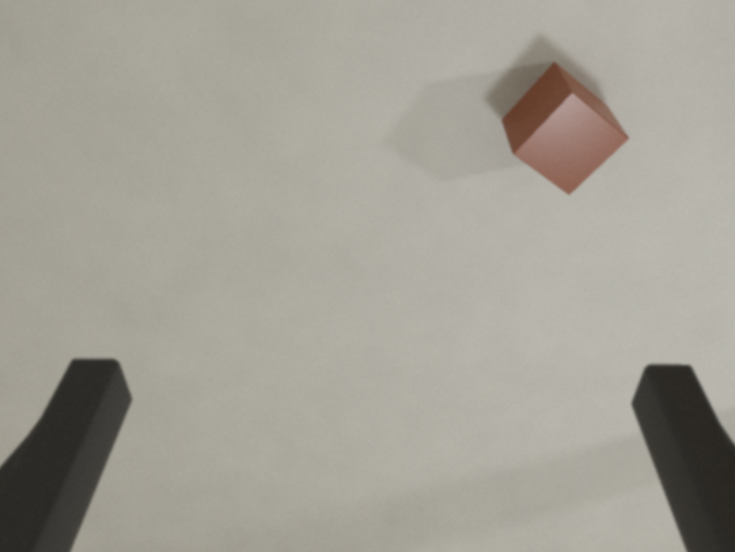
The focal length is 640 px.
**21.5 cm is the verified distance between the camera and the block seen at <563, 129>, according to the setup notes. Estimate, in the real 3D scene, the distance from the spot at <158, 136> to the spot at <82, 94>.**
3 cm

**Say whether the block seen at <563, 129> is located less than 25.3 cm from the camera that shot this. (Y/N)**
Y

